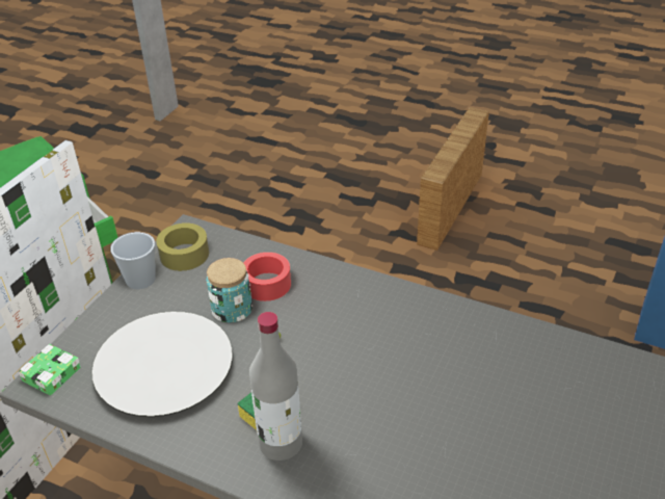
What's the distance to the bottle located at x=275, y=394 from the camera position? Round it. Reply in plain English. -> Depth: 1.2 m.
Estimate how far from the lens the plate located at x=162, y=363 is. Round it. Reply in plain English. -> 1.5 m.
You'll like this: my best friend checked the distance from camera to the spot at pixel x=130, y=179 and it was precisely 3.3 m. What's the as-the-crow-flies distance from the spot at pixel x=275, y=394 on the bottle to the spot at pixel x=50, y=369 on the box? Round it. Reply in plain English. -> I get 0.5 m.
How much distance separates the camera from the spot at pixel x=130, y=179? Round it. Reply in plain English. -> I'll go with the given 3.3 m.
